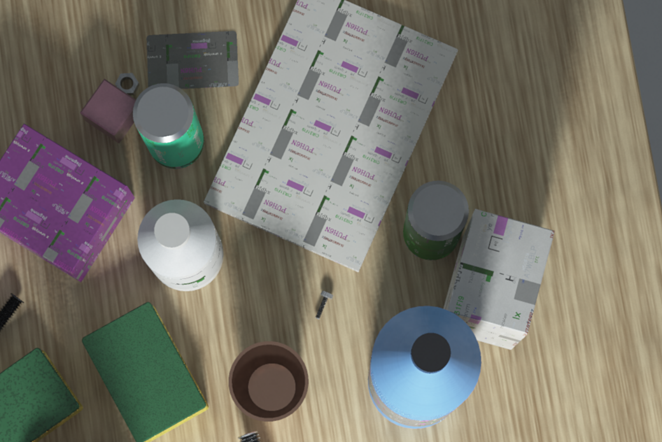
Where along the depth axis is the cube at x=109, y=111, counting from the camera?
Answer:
170 cm
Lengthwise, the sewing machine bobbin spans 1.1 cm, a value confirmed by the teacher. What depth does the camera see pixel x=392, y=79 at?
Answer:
173 cm
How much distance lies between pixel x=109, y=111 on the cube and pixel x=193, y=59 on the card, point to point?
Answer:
10 cm
